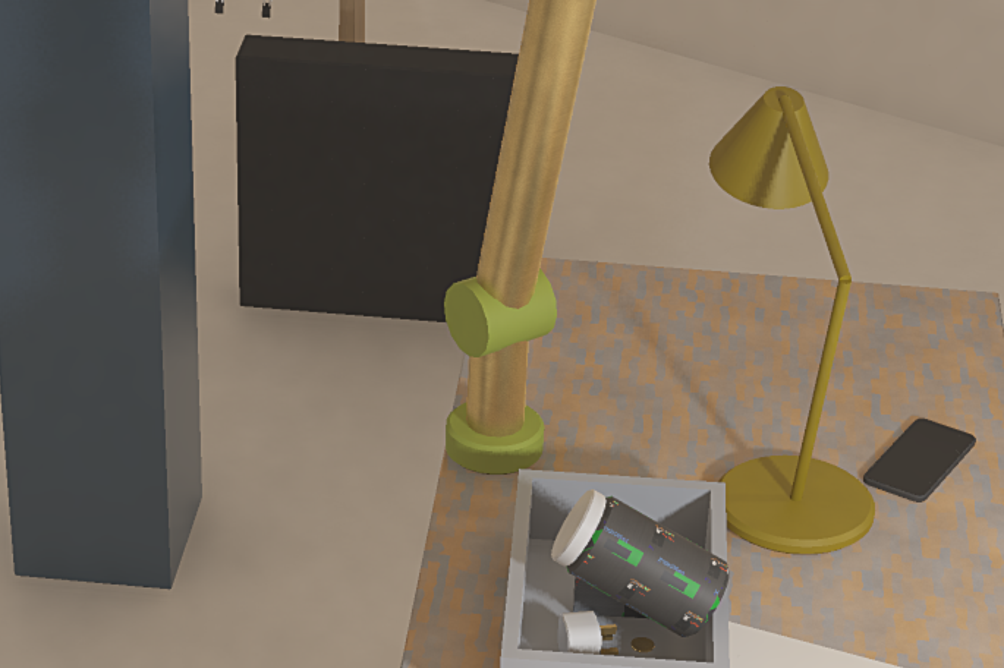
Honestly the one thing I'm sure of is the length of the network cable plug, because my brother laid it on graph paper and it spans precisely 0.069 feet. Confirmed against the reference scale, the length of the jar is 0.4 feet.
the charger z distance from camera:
6 feet.
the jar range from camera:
5.9 feet.
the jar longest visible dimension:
0.4 feet.
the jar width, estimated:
0.2 feet.
